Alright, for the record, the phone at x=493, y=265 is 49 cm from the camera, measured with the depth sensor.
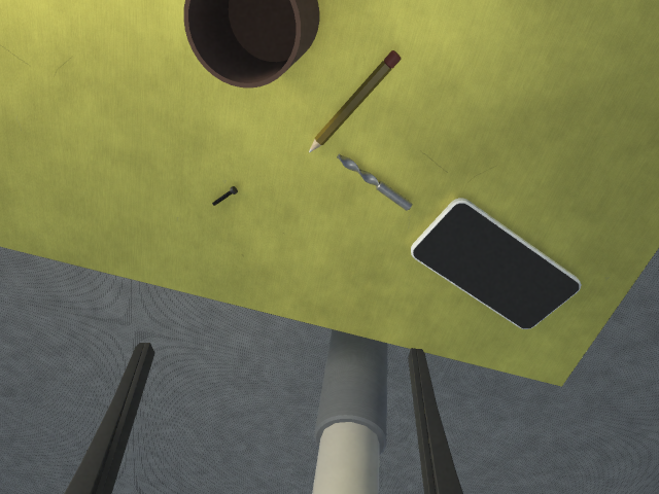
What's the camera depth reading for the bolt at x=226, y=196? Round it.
49 cm
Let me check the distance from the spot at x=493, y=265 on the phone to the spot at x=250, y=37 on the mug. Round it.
32 cm
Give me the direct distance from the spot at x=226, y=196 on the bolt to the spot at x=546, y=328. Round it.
39 cm
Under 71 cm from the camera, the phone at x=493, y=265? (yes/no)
yes
